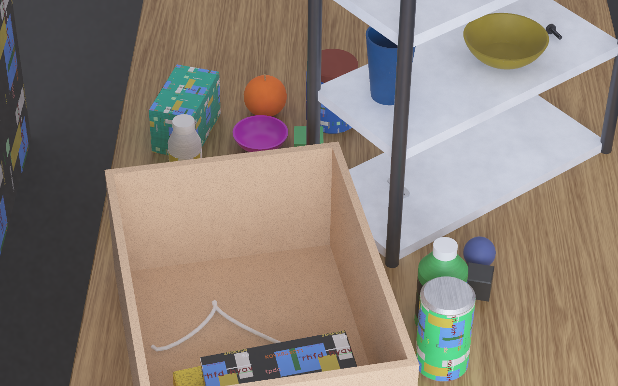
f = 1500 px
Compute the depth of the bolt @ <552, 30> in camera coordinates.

2.08 m

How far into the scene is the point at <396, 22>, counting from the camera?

1.8 m

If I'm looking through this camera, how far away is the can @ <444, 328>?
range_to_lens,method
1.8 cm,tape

1.8 cm can't be right. It looks like about 1.78 m.

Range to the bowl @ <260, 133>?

2.21 m

